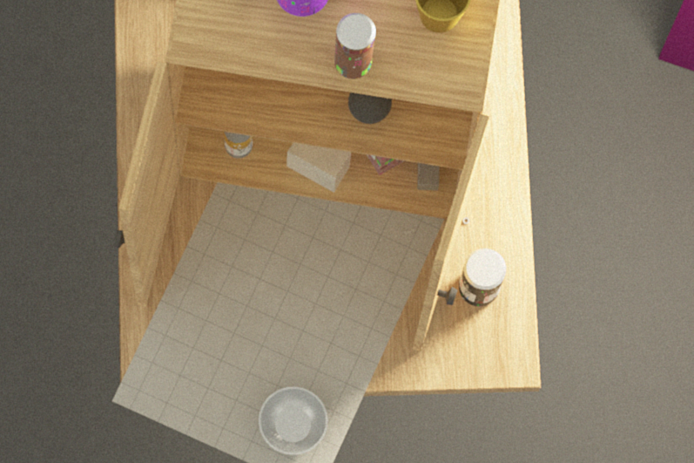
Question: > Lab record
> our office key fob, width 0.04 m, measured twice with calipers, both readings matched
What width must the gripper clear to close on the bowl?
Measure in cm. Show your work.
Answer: Depth ≈ 411.4 cm
Endpoints: (259, 421), (326, 421)
Span in the image = 326 - 259 = 67 px
Focal length ≈ 2600 px
Actual span = depth * span in the image / focal length = 411.4 * 67 / 2600 = 10.6 cm
